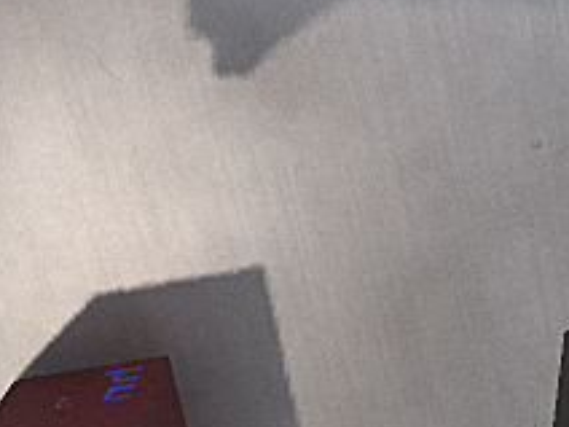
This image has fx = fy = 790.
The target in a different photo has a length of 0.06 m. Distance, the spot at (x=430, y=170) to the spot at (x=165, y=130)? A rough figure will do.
0.07 m

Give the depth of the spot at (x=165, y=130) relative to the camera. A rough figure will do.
0.19 m

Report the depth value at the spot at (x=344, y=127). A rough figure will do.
0.19 m

